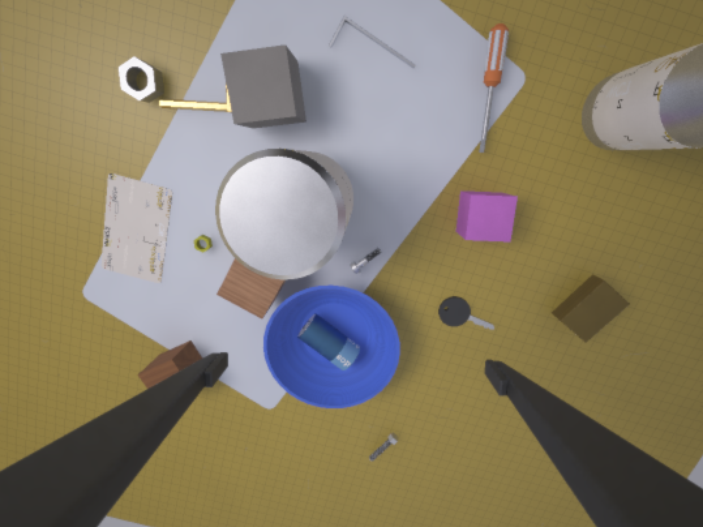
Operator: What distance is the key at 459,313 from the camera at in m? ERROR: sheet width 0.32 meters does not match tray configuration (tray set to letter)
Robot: 0.33
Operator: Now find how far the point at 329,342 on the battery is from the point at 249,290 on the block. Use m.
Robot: 0.08
